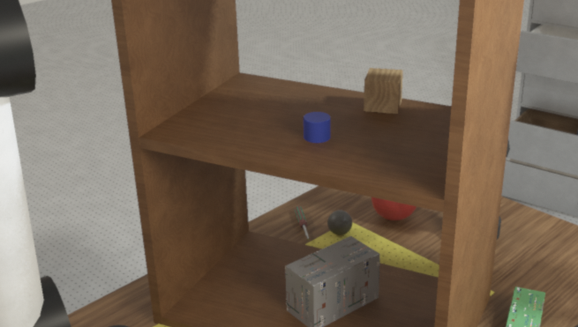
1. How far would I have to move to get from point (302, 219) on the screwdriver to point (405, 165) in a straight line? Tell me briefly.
About 47.1 cm apart.
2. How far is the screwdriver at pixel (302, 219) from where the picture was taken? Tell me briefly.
136.3 cm.
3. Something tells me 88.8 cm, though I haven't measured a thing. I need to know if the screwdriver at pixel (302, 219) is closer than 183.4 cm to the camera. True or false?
true
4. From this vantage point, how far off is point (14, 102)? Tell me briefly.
I'd estimate 388 cm.
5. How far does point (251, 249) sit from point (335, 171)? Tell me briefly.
It comes to 41.5 cm.
